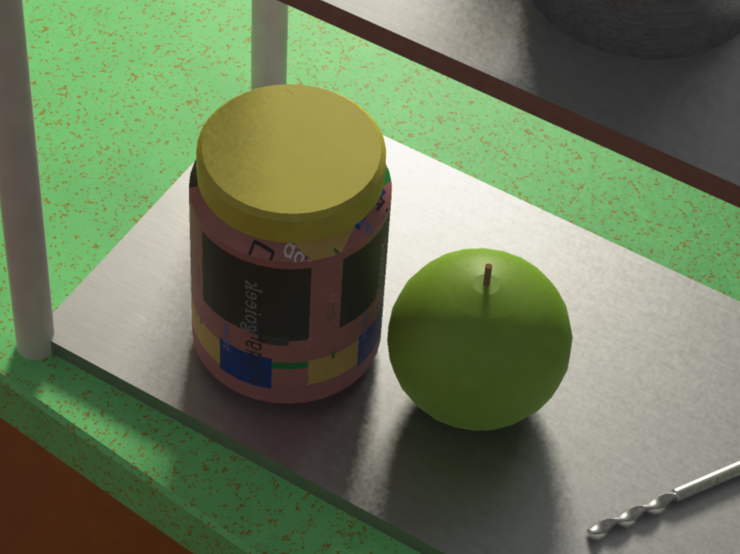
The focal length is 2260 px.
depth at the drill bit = 832 mm.
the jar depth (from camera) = 796 mm.
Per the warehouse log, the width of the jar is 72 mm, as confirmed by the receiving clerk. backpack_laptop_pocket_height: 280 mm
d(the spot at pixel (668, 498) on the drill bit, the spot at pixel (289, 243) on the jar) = 173 mm.
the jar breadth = 72 mm.
